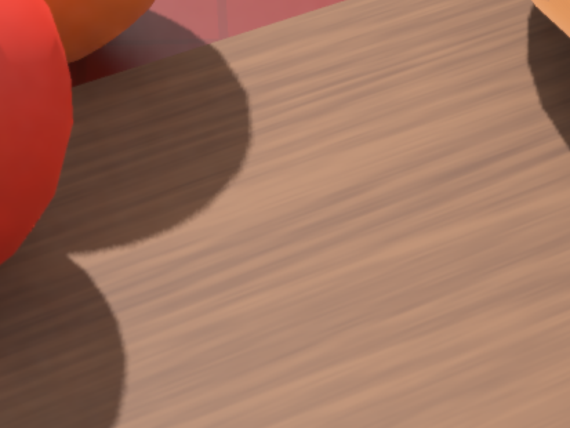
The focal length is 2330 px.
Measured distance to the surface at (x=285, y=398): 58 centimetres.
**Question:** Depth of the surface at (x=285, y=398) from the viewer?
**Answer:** 58 centimetres

